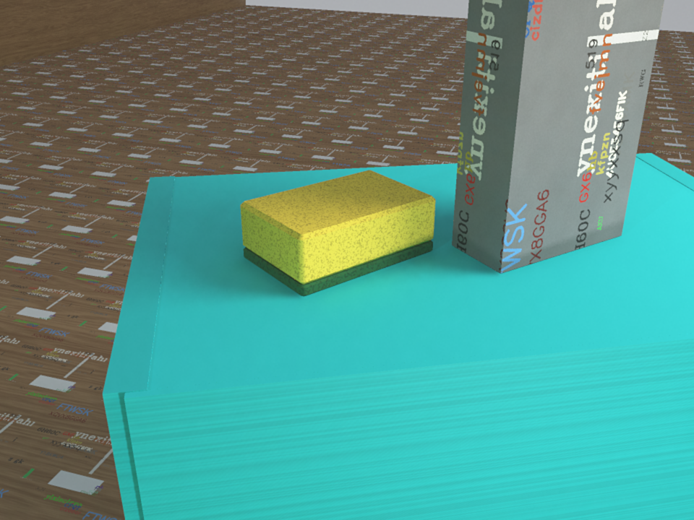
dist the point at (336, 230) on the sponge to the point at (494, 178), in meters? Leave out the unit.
0.082

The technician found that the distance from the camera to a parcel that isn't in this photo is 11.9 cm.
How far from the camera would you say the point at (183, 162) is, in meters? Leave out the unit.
2

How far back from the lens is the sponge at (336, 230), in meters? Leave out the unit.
0.342

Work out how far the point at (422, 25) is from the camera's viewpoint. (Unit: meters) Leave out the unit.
4.355

